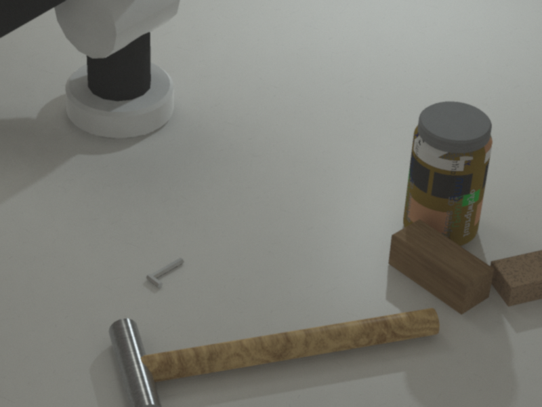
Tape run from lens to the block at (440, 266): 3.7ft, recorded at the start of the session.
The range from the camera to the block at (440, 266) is 3.7ft.
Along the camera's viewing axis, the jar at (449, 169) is 3.7ft out.
